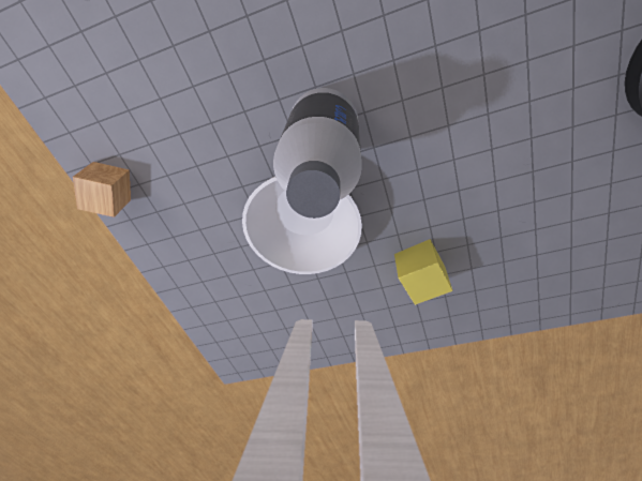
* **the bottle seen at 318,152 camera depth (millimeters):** 220
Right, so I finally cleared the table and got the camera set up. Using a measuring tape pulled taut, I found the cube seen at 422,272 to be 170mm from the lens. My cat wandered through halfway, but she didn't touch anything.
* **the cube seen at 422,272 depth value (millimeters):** 170
